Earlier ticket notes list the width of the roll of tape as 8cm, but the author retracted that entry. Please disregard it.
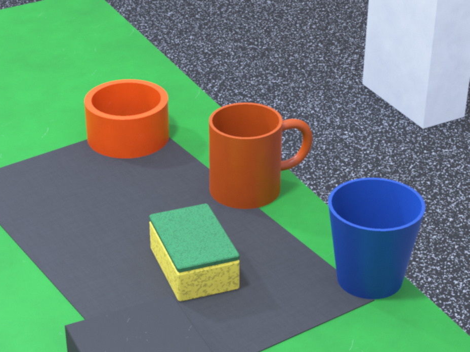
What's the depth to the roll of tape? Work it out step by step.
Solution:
Actual span ≈ 8.8 cm
Edge pixels: (86, 120), (168, 117)
Apparent span = sqrt((168 - 86)^2 + (120 - 117)^2) = 82 px
Focal length ≈ 1160 px
Distance from the camera = focal length * actual span / apparent span = 1160 * 8.8 / 82 = 124.5 cm
